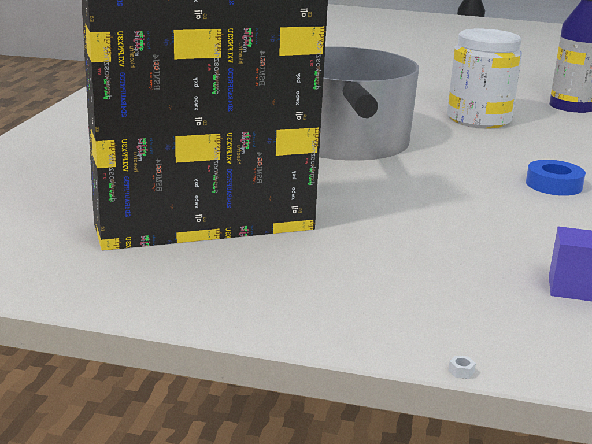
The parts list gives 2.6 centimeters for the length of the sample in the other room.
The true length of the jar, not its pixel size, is 13 centimeters.
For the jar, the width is 8 centimeters.
